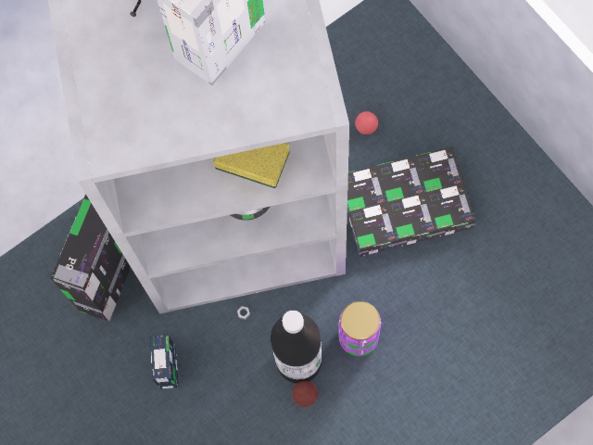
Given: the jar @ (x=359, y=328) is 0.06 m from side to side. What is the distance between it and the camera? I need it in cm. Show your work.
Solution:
Actual span = 6.0 cm (given)
Edge pixels: (339, 328), (380, 328)
Span in pixels = 380 - 339 = 41 px
Focal length ≈ 1190 px
Distance = focal length × actual span / span in pixels = 1190 × 6.0 / 41 = 174.1 cm
